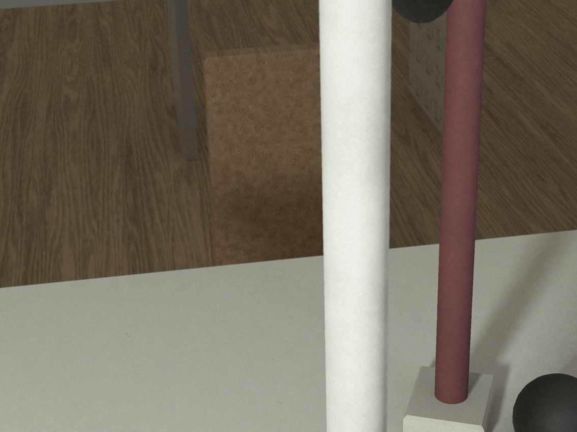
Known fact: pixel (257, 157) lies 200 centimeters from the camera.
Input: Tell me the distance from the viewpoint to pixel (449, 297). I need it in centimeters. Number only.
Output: 73.3
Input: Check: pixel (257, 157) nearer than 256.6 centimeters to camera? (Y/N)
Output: Y
